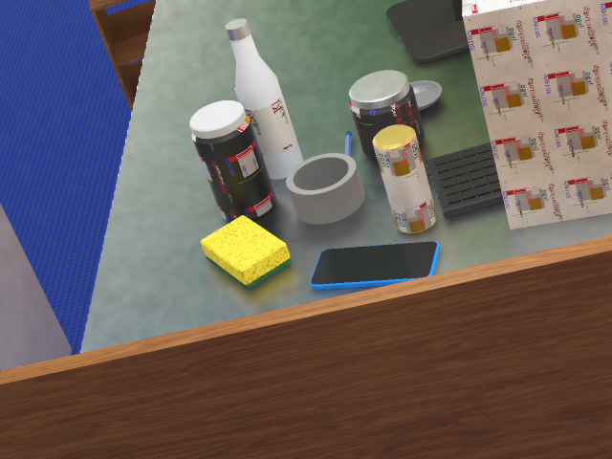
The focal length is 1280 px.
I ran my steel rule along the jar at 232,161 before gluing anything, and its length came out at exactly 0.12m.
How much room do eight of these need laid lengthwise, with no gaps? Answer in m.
Going by the figure you gave, it's 0.96m.
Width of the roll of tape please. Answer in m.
0.07m wide.
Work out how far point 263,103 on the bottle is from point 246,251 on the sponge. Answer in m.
0.17m
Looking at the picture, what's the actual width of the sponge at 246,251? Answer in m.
0.06m wide.
